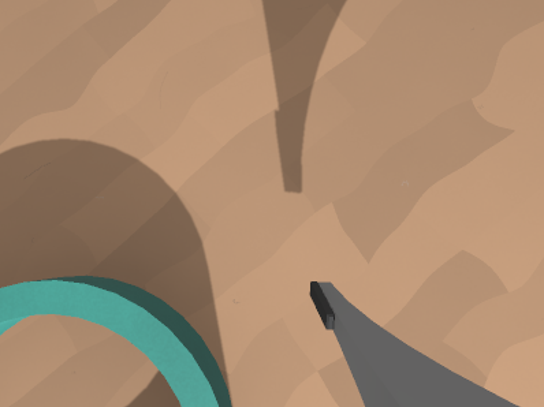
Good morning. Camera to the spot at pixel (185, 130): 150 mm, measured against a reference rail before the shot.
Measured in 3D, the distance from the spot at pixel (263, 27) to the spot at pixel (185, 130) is 43 mm.
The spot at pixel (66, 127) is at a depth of 148 mm.
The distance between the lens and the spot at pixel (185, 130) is 150 mm.
